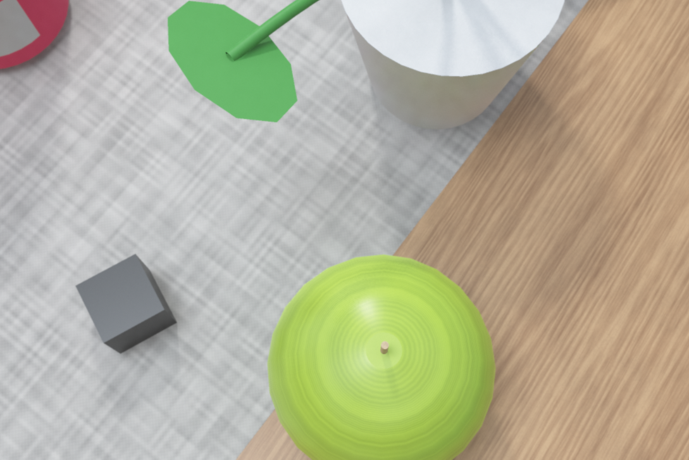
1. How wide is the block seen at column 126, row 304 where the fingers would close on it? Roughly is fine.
I'd put it at 3 centimeters.
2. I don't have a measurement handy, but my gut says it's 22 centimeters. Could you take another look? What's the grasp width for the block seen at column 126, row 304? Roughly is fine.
Around 3 centimeters across.
